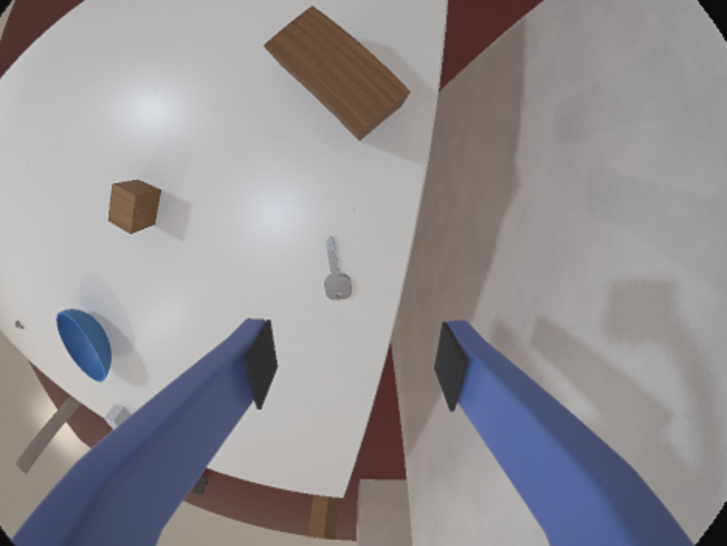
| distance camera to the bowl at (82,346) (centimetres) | 23.3 |
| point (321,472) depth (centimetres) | 32.7 |
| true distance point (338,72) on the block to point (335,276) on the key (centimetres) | 14.2 |
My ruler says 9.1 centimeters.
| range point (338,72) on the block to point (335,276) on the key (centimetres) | 9.1 |
